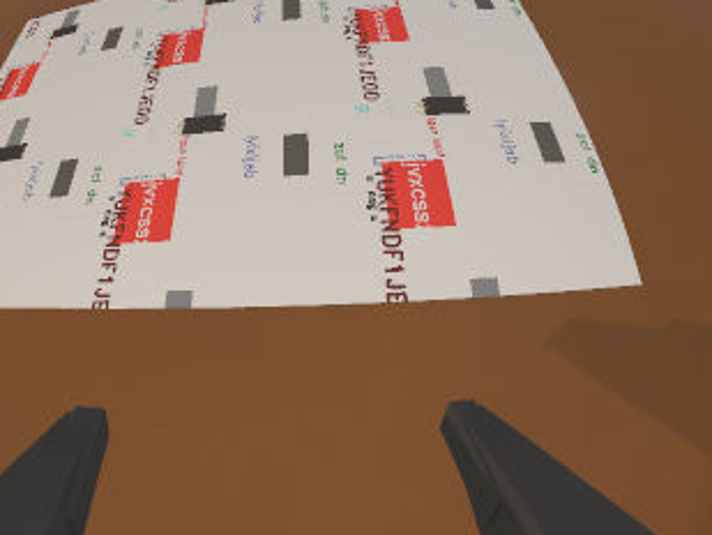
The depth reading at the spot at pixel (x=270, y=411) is 14.1 cm.
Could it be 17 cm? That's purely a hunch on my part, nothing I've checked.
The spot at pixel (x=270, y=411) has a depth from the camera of 14.1 cm.
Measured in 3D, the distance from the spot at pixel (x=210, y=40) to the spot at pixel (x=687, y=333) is 23.9 cm.
